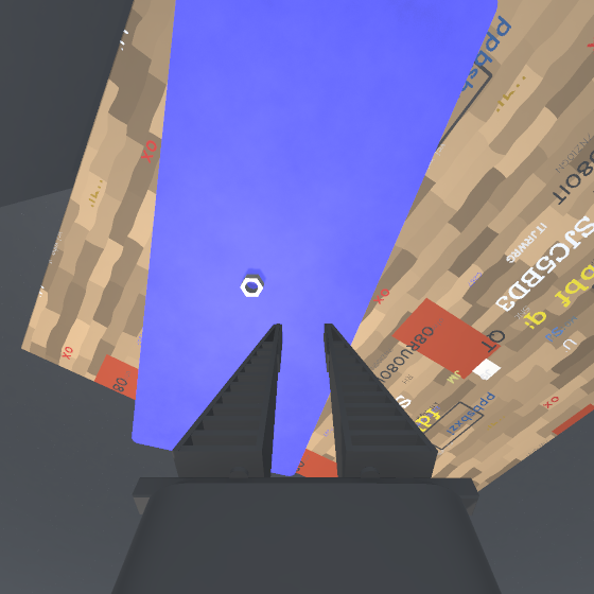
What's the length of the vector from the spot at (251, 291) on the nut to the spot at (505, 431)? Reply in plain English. Straight-line distance, the spot at (251, 291) on the nut to the spot at (505, 431): 464 millimetres.
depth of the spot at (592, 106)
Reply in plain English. The depth of the spot at (592, 106) is 350 millimetres.
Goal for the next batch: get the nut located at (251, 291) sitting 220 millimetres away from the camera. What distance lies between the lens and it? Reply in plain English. The distance from the camera to the nut located at (251, 291) is 446 millimetres.
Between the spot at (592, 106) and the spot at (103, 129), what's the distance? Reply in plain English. Going straight from the spot at (592, 106) to the spot at (103, 129) covers 511 millimetres.
